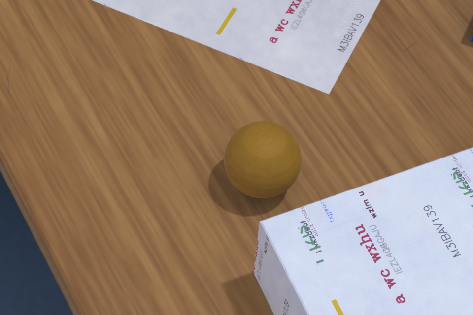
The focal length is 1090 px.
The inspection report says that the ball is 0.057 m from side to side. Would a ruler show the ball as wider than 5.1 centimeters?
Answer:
yep
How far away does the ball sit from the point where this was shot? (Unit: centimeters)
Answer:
78.9 centimeters
